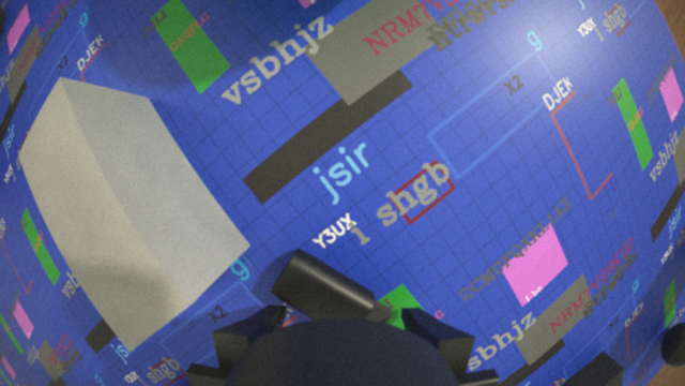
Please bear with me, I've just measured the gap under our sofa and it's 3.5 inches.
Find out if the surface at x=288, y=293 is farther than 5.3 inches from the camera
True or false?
False
